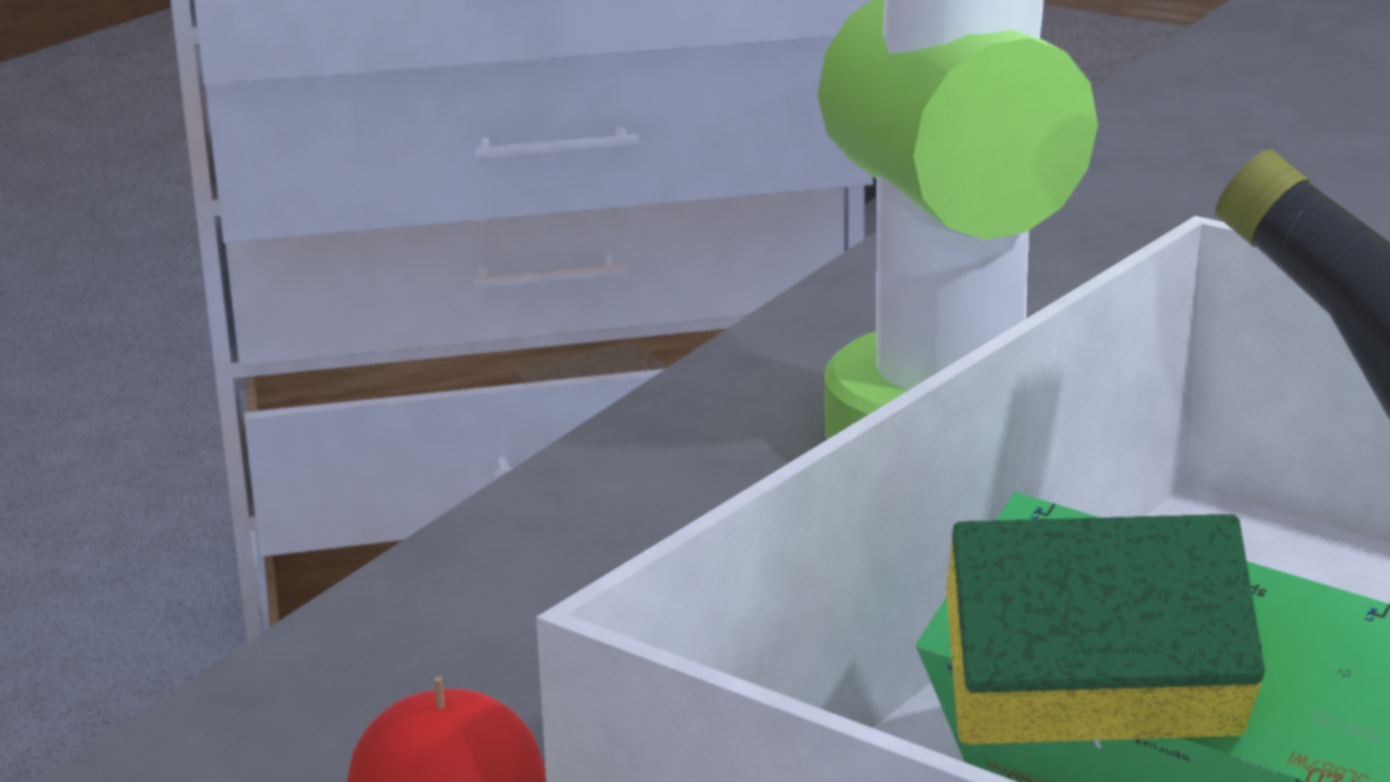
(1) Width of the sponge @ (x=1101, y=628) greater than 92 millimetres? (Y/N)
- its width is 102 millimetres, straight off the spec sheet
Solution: Y
